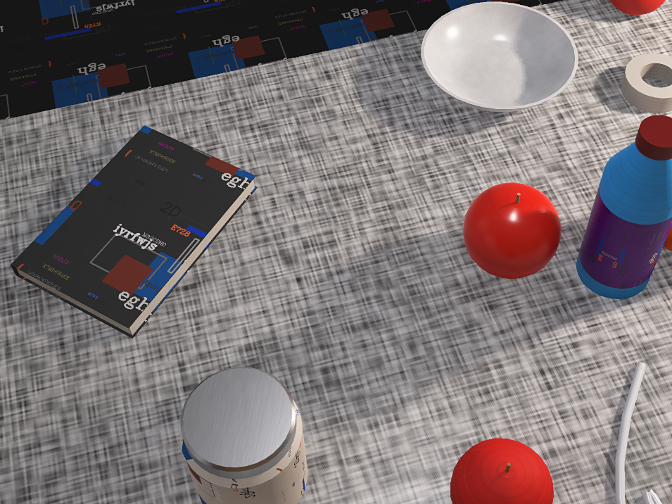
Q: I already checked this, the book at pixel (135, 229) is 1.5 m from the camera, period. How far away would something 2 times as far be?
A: 3 m.
